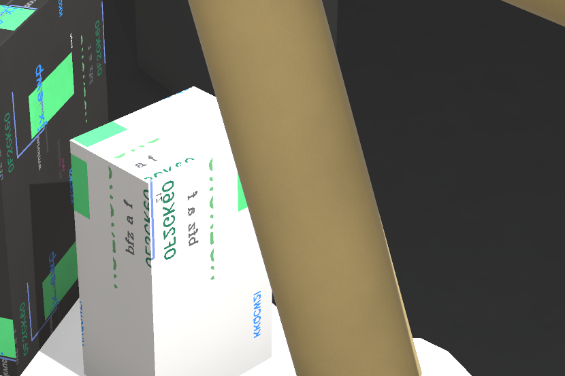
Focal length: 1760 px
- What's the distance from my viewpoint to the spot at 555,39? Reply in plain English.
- Roughly 277.7 cm.
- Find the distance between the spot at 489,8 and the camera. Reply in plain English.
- Looks like 287.6 cm.
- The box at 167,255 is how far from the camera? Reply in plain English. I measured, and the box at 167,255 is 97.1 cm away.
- That's 97.1 cm.
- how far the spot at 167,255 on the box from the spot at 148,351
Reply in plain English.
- Straight line: 6.4 cm.
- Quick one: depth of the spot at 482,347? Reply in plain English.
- That's 217.1 cm.
